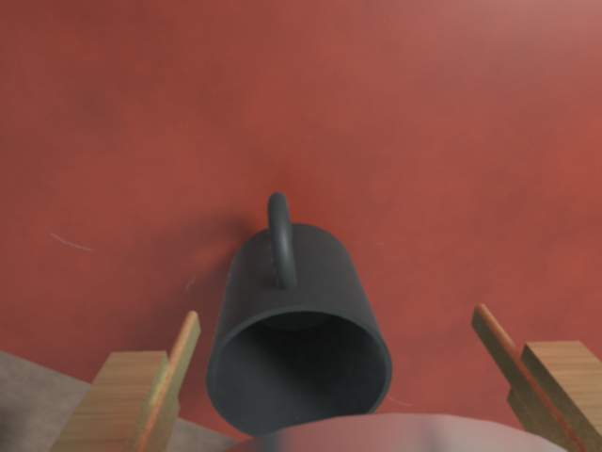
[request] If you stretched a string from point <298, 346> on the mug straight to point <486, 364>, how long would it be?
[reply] 17.2 cm
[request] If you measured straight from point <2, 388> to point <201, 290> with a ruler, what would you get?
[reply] 162.2 cm
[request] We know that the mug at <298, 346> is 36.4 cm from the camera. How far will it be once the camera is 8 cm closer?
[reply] 28.4 cm
